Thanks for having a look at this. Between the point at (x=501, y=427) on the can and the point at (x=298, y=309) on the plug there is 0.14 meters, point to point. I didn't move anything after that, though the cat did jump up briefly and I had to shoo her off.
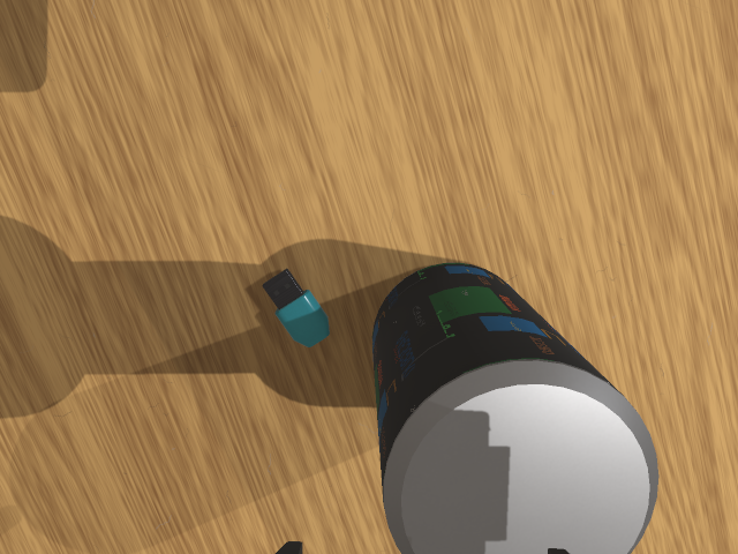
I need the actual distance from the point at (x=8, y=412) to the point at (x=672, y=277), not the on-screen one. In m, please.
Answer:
0.323
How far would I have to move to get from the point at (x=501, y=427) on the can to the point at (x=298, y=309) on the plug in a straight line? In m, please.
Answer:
0.14
